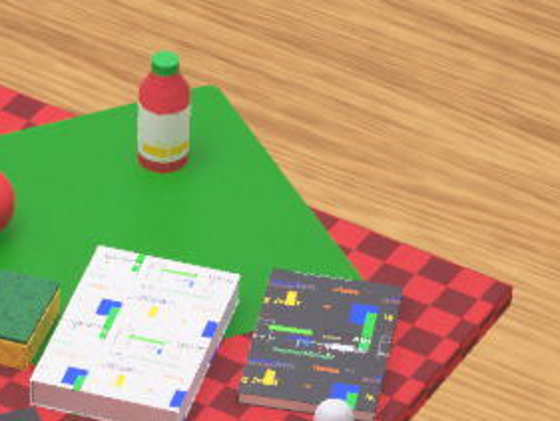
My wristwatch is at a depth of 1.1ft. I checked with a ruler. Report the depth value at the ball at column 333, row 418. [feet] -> 12.3
